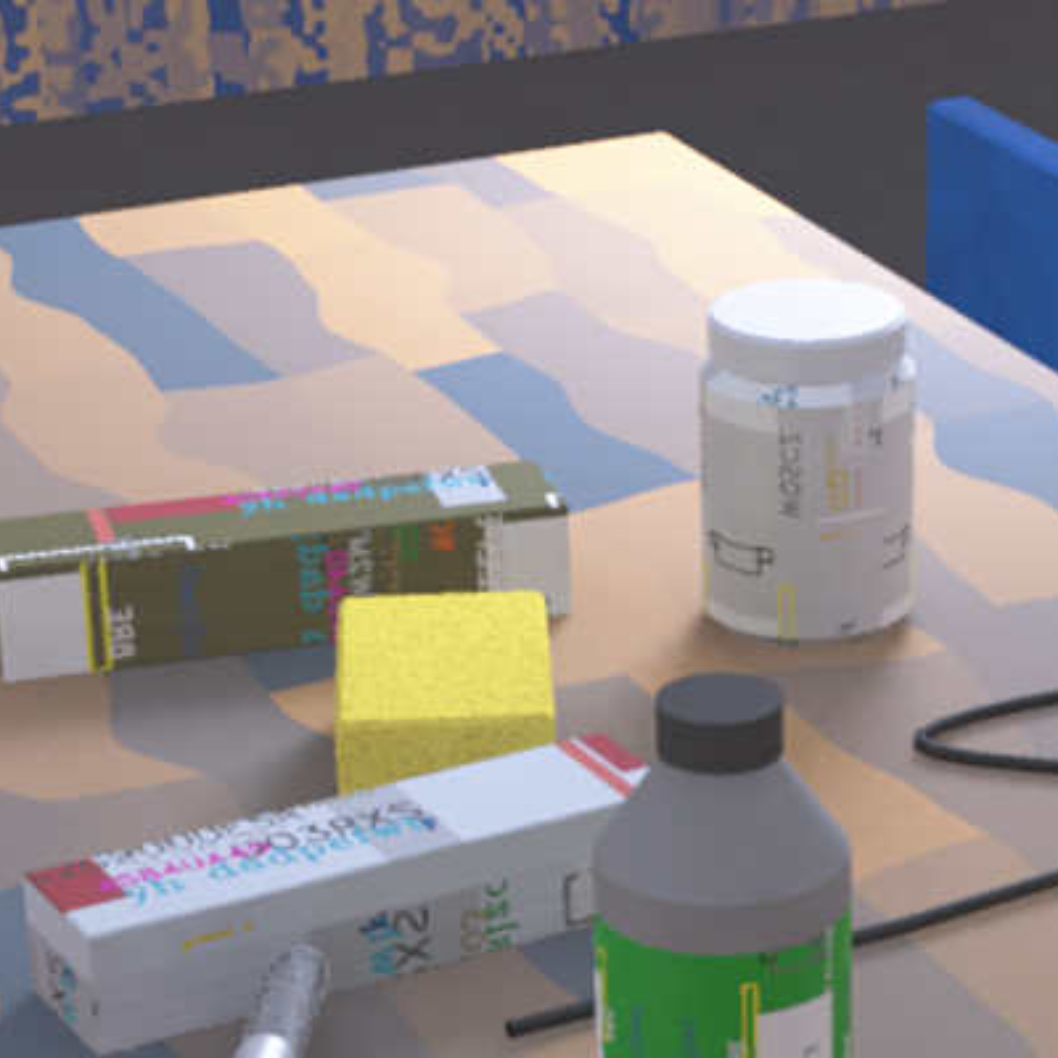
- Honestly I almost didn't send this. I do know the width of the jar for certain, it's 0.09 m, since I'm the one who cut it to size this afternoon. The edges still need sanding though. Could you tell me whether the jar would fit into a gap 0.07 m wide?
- no
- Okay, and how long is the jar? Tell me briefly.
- 0.15 m end to end.
